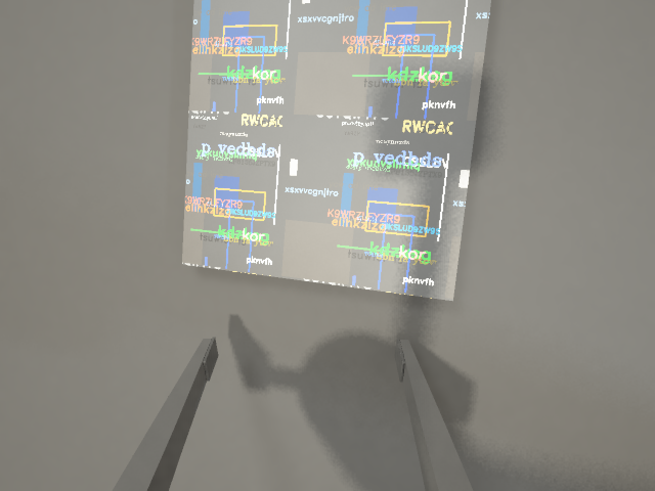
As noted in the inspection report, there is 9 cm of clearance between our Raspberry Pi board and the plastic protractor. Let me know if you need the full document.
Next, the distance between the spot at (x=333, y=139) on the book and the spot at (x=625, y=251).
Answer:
approx. 12.9 cm
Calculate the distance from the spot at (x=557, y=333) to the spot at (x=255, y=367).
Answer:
approx. 14.3 cm
